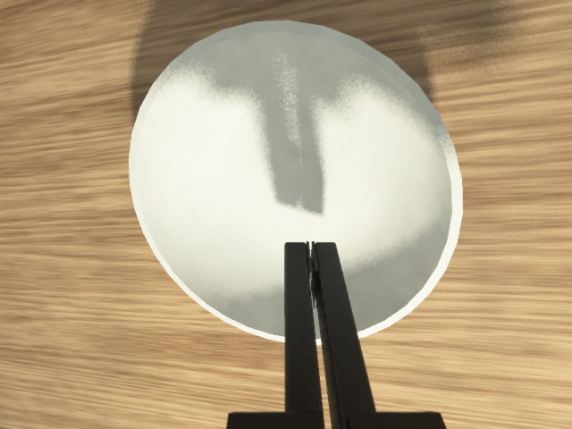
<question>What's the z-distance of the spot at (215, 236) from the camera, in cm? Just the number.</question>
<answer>17.1</answer>
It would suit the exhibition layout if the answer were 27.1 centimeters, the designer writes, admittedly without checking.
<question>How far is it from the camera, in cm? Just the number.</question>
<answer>17.1</answer>
